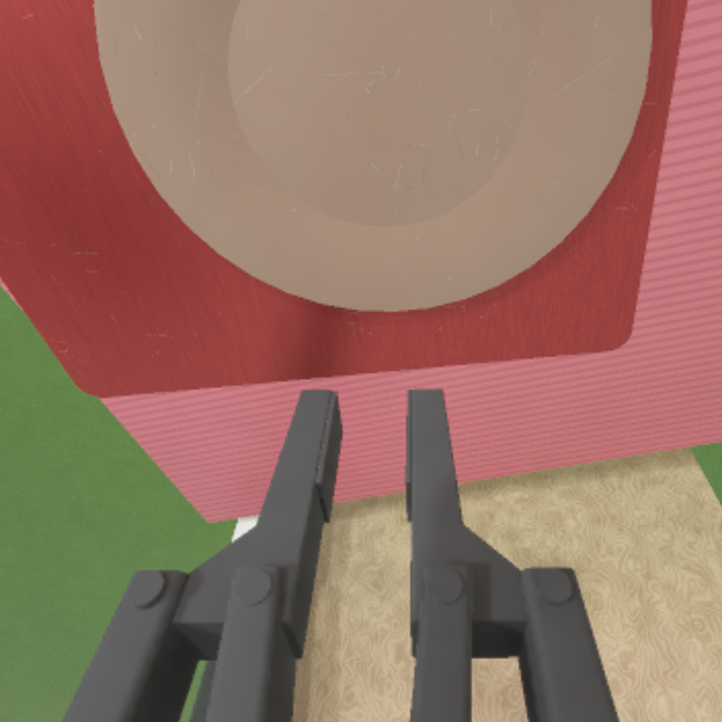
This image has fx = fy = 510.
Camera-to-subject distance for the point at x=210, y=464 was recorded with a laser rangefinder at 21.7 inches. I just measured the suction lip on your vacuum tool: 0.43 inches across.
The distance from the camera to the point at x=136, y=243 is 14.7 inches.
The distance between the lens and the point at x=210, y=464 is 21.7 inches.
